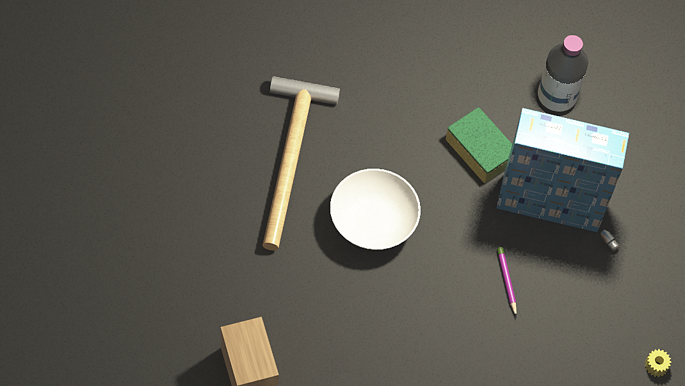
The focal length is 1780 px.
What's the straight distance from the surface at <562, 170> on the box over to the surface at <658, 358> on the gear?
0.32 meters
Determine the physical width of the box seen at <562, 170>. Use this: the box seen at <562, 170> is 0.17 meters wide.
0.17 meters
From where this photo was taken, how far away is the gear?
2.77 meters
